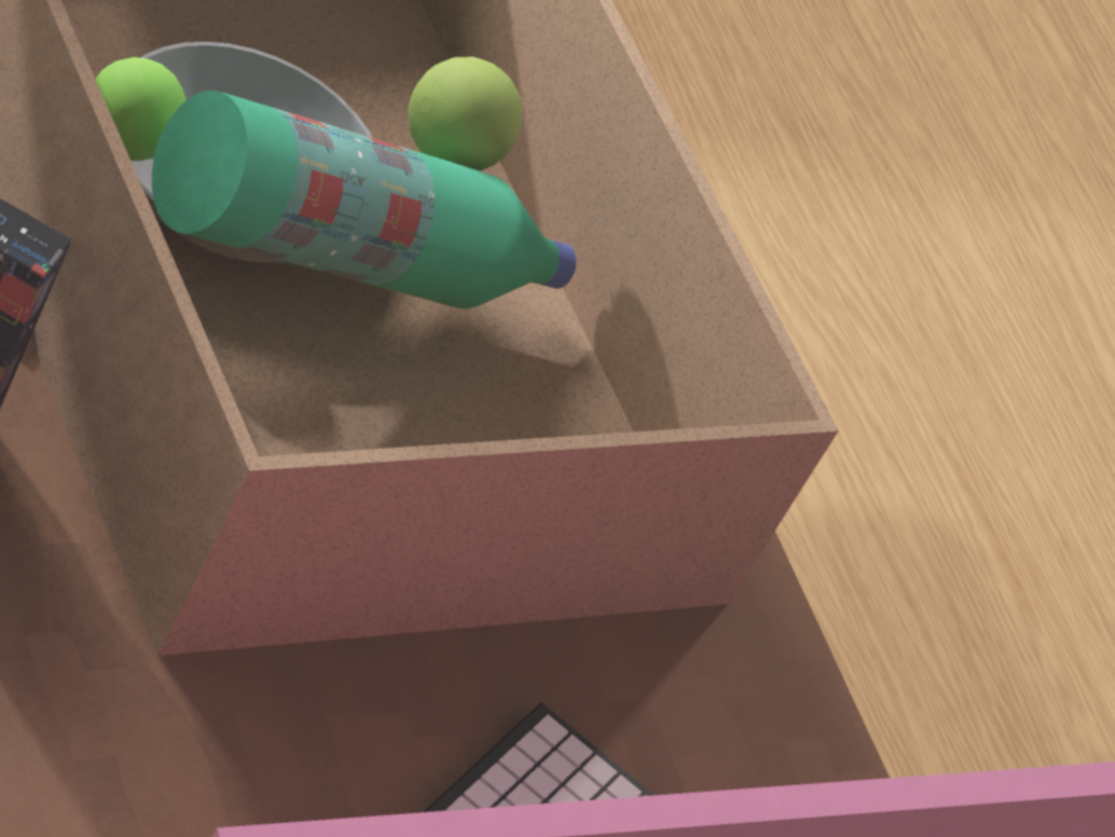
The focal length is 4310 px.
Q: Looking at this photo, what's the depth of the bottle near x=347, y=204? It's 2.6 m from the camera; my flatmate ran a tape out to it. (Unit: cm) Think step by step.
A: Distance from the camera ≈ 260.0 cm (your figure)
Answer: 260.0 cm
